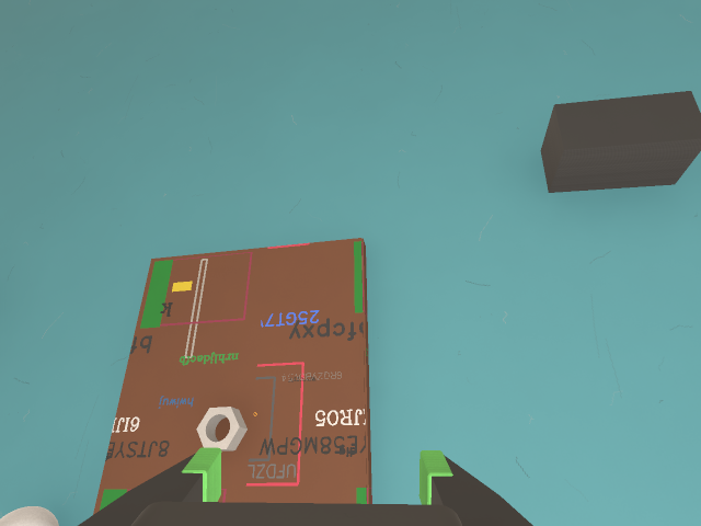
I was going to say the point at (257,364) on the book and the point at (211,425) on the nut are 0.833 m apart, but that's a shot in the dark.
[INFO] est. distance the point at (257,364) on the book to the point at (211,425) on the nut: 0.037 m
